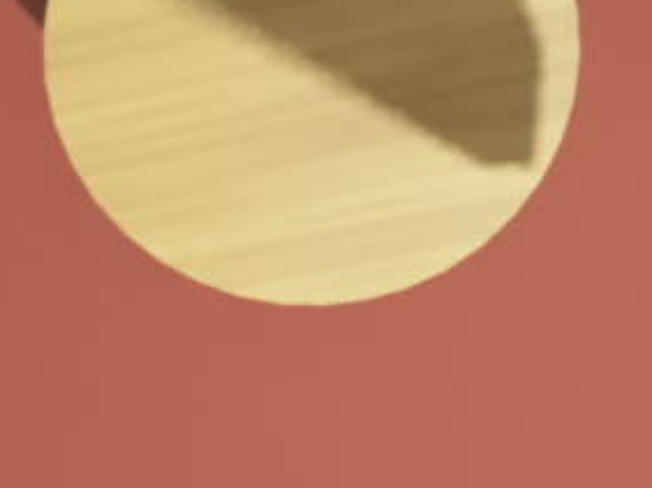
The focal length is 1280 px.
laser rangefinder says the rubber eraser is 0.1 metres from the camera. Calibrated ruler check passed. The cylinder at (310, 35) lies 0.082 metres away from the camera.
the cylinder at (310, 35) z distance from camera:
0.082 metres
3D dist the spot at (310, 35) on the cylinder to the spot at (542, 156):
0.018 metres
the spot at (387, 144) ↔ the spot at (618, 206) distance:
0.034 metres
